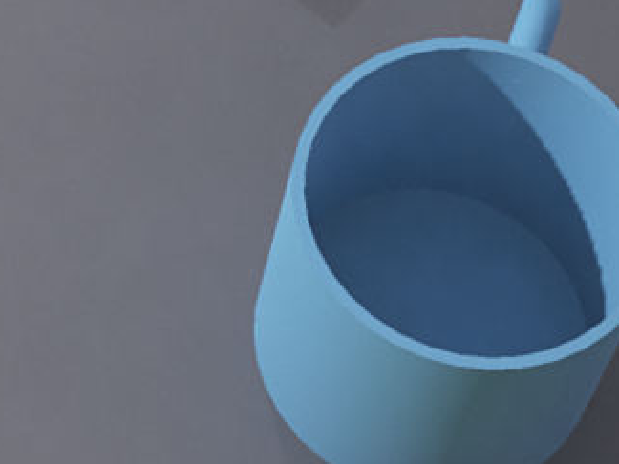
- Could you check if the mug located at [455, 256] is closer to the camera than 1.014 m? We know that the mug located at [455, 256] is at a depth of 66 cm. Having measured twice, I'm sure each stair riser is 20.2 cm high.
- yes
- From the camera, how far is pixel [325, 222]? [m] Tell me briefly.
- 0.66 m.
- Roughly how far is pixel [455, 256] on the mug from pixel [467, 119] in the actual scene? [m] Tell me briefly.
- Straight line: 0.036 m.
